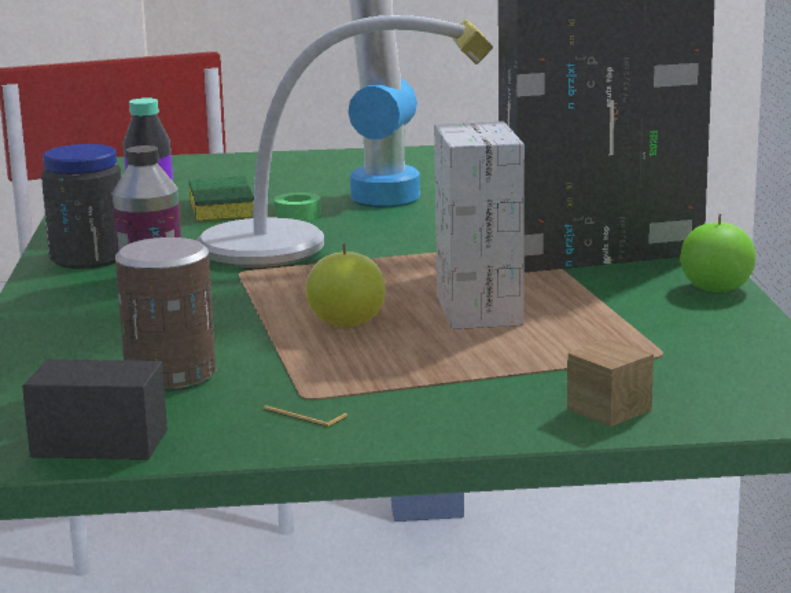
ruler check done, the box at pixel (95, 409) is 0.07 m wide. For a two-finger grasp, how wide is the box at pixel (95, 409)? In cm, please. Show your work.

Actual span = 7.0 cm (given)
There's nothing to calculate: the width is 7.0 cm.
